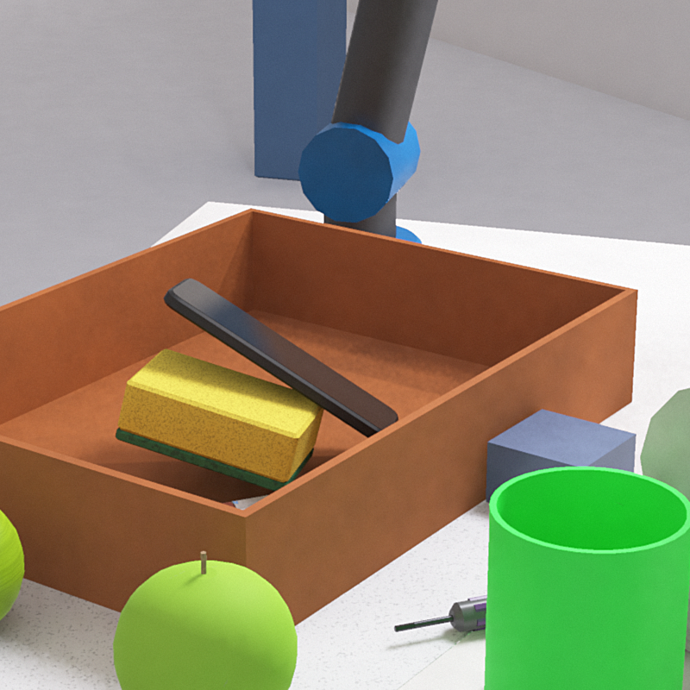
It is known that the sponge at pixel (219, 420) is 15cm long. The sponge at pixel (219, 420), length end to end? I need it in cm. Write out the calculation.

Real size: about 15.0 cm (as stated)
No estimate is needed, so the answer is 15.0 cm.
